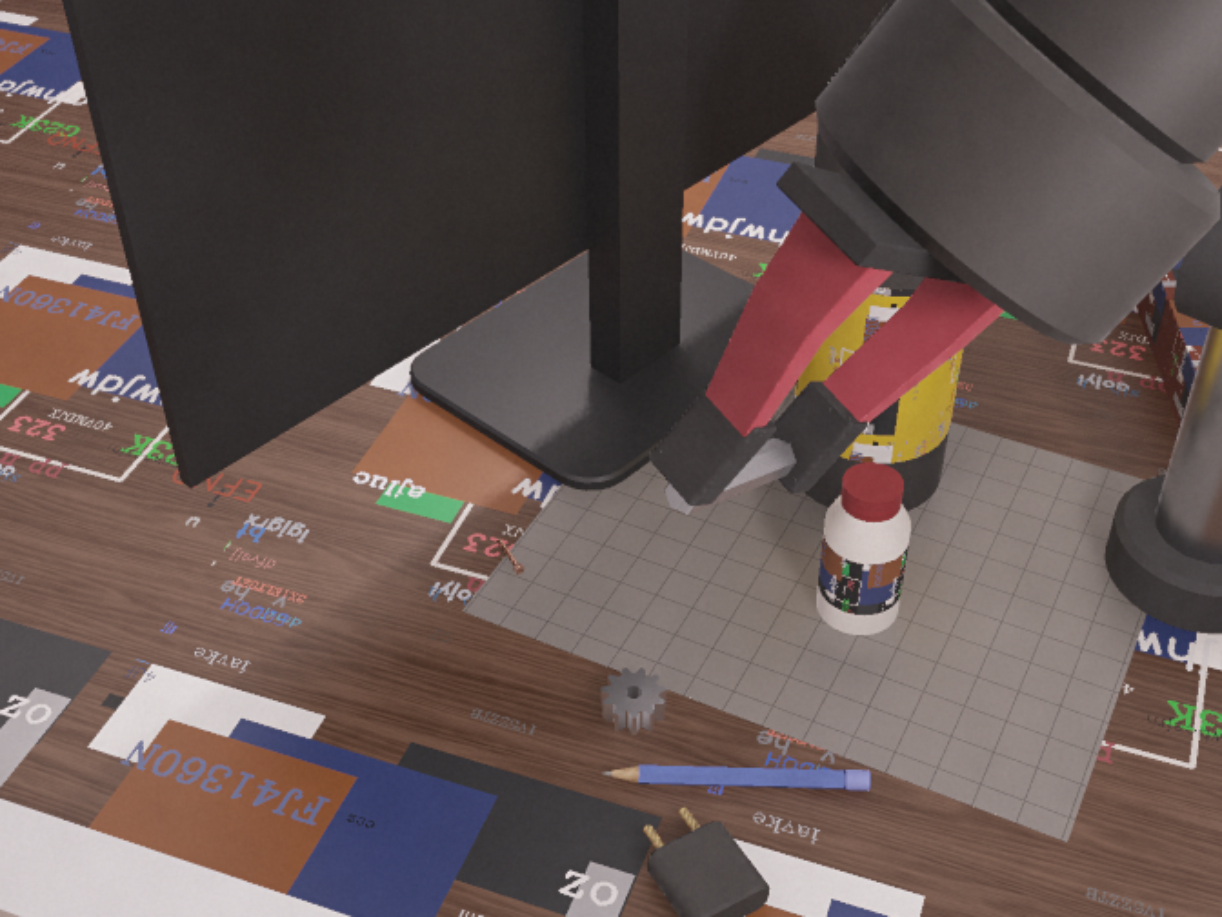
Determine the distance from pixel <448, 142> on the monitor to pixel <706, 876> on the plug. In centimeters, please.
About 37.5 centimetres, straight-line.

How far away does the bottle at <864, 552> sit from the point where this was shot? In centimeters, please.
Maybe 78.6 centimetres.

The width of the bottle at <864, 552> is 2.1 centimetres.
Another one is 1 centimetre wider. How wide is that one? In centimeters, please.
That would be 3.1 centimetres.

